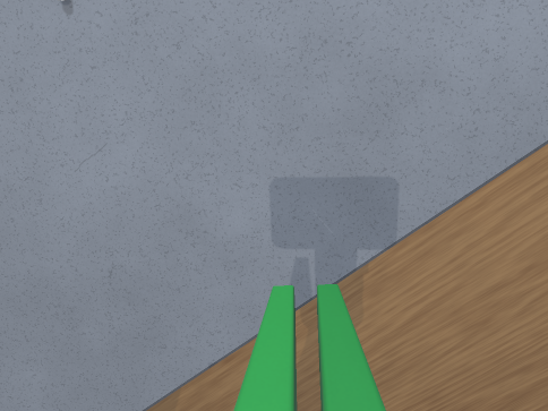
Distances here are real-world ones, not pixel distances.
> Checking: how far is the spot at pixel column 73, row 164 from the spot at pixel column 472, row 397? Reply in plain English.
I'd say 124.5 cm.
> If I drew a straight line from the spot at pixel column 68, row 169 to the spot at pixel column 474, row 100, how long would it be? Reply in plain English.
Around 15.3 cm, point to point.
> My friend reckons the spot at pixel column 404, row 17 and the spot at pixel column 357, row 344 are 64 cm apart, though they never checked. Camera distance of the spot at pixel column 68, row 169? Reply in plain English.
I'd estimate 25 cm.
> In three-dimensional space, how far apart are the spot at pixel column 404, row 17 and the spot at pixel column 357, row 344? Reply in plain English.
Just about 12.2 cm.
